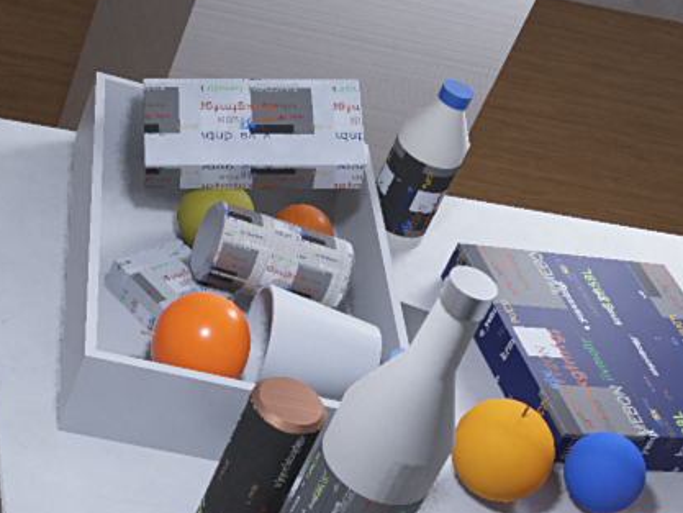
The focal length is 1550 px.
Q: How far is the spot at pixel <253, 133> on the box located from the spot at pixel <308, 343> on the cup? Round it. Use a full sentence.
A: Measured point to point, the spot at pixel <253, 133> on the box and the spot at pixel <308, 343> on the cup are 22 cm apart.
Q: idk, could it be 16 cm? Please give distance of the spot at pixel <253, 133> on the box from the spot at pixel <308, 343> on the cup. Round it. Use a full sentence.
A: Between the spot at pixel <253, 133> on the box and the spot at pixel <308, 343> on the cup, the distance is 22 cm.
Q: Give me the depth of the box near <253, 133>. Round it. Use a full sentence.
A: The box near <253, 133> has a depth from the camera of 131 cm.
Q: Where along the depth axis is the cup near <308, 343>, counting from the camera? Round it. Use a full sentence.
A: The cup near <308, 343> sits 118 cm from the camera.
